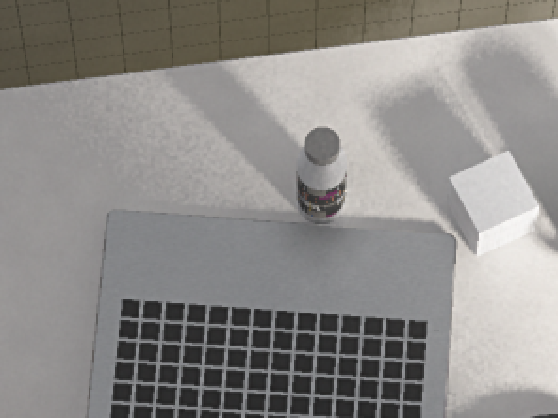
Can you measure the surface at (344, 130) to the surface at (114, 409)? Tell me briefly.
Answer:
Going straight from the surface at (344, 130) to the surface at (114, 409) covers 33 cm.
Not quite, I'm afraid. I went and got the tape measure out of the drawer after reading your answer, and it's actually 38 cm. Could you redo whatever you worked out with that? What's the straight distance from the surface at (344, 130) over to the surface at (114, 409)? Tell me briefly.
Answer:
A string stretched from the surface at (344, 130) to the surface at (114, 409) would measure 38 cm.
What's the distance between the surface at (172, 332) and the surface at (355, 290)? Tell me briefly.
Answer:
Going straight from the surface at (172, 332) to the surface at (355, 290) covers 19 cm.
